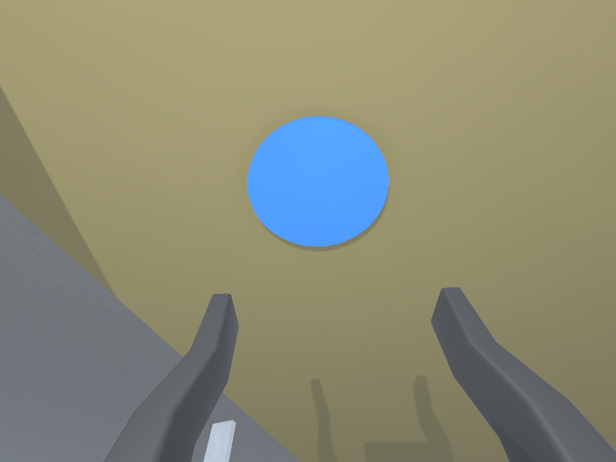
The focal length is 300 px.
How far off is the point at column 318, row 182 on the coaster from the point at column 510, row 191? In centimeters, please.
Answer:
13 centimeters
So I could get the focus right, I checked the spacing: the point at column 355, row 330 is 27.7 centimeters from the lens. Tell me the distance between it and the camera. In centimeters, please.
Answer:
27.7 centimeters
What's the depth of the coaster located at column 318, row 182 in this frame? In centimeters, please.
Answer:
19 centimeters
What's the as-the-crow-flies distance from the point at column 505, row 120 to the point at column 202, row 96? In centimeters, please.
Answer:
16.8 centimeters
